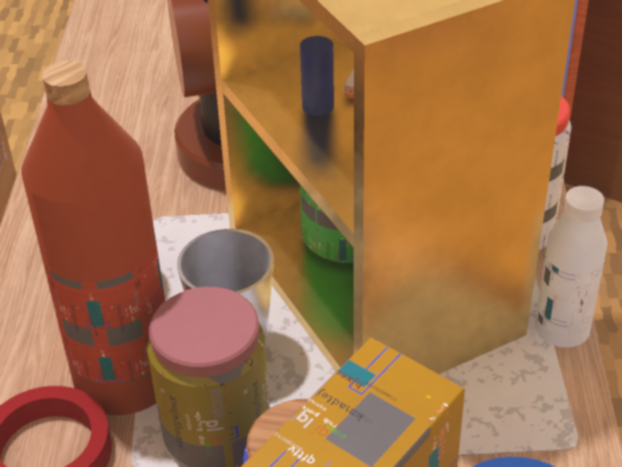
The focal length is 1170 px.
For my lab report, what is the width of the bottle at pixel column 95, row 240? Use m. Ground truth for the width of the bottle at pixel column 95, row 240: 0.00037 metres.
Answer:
That 0.00037 metres doesn't fit this picture. I'd estimate 0.086 metres.
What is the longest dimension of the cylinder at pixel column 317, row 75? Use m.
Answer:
about 0.065 metres
